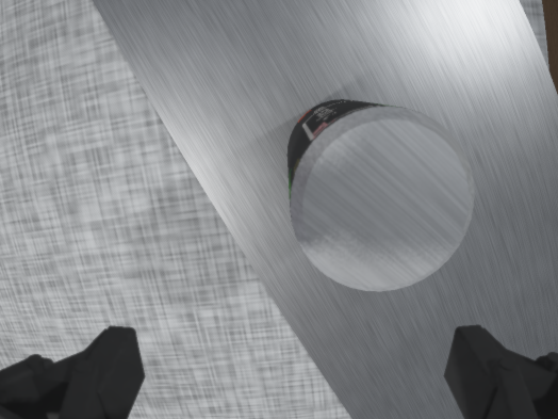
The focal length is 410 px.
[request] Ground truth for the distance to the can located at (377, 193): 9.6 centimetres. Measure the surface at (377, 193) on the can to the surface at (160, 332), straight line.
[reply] 16 centimetres
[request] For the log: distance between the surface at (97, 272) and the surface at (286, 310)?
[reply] 10.1 centimetres
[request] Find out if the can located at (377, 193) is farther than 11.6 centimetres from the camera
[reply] No
